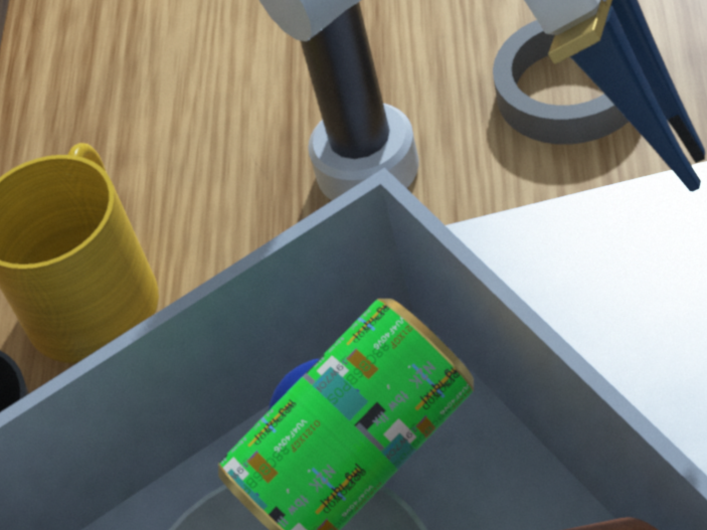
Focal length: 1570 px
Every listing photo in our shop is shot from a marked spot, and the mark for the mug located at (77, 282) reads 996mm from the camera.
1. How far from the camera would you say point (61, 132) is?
Approximately 1204mm
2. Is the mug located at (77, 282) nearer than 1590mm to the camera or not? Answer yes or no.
Yes
